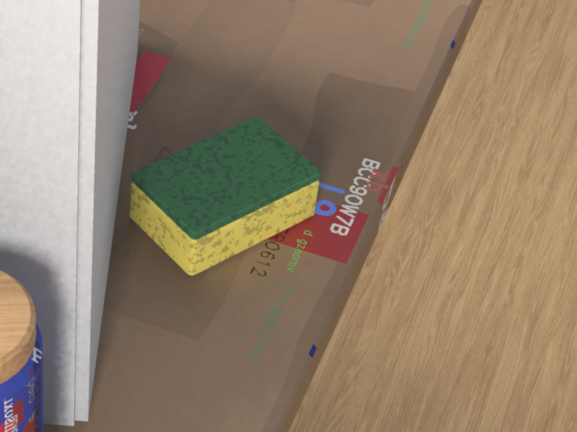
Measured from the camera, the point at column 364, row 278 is 219.1 cm away.
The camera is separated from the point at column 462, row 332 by 213.7 cm.
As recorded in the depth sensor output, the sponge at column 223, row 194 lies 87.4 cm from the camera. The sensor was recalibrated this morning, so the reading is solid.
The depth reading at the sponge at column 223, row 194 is 87.4 cm.
